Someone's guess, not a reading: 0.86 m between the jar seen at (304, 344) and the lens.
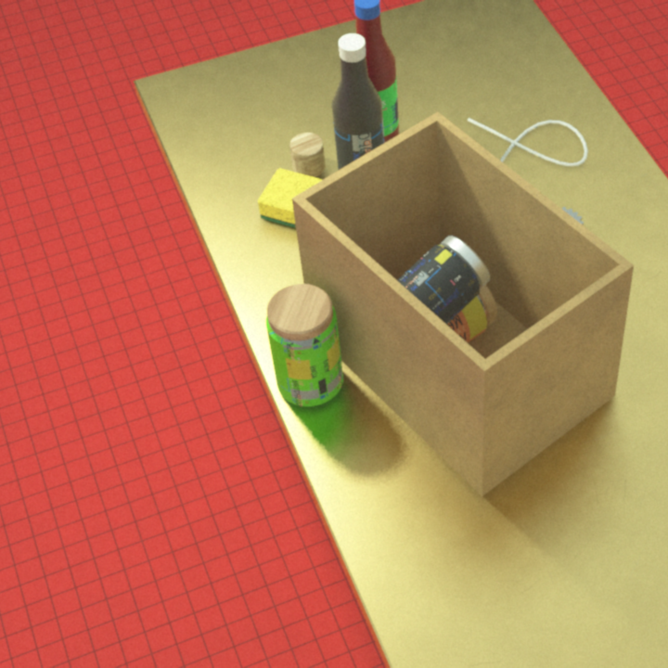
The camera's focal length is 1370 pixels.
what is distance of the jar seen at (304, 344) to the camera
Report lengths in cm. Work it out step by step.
Physical span ≈ 7.2 cm
Endpoints: (271, 351), (338, 339)
Span in pixels = sqrt((338 - 271)^2 + (351 - 339)^2) = 68 px
Depth = focal length * physical span / span in pixels = 1370 * 7.2 / 68 = 145.1 cm
